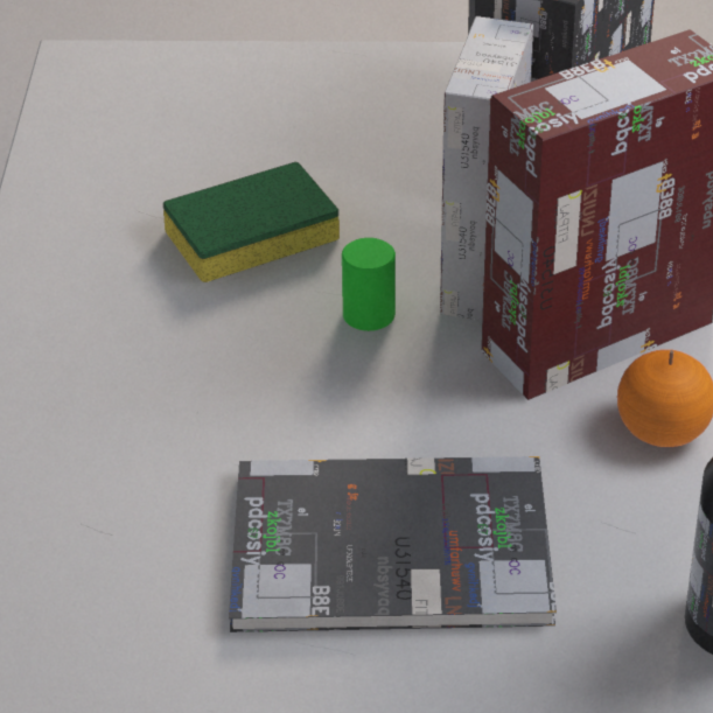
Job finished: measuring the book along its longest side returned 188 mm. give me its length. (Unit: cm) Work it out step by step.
Real size = 18.8 cm (given)
There's nothing to calculate: the length is 18.8 cm.
